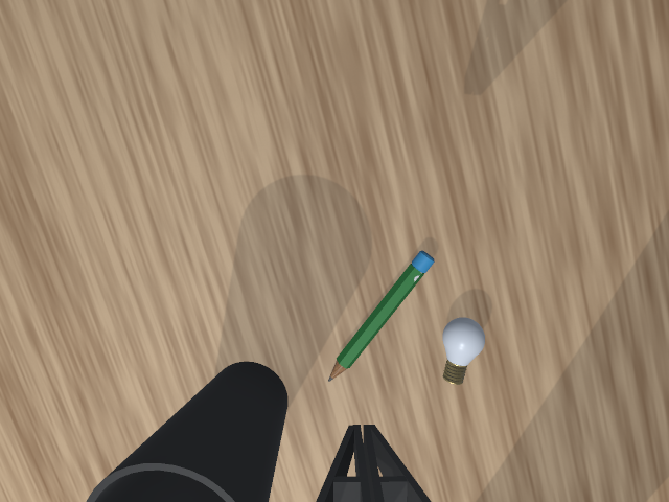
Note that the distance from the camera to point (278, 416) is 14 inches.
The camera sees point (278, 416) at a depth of 14 inches.
